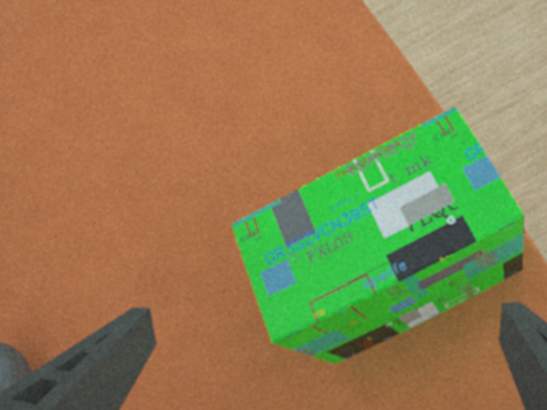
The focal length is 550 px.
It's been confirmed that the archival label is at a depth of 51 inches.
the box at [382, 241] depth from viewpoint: 6.9 inches
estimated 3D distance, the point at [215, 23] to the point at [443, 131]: 8.5 inches
